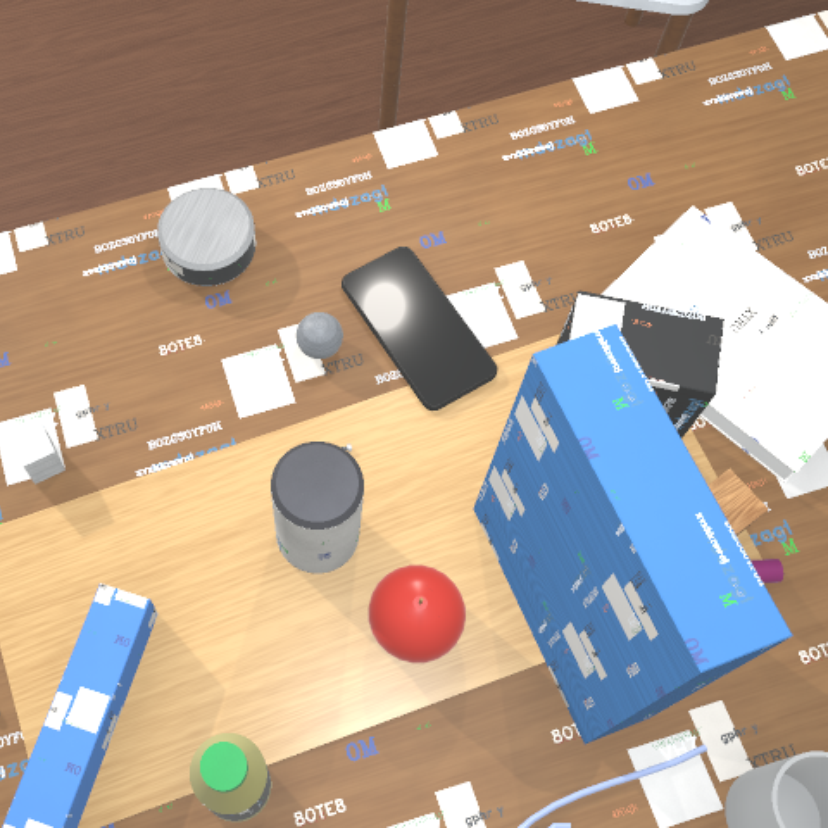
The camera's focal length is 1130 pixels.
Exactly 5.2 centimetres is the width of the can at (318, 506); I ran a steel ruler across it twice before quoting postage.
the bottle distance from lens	60.9 centimetres
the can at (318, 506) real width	5.2 centimetres
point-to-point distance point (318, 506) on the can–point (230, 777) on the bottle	16.1 centimetres
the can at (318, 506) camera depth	66.9 centimetres
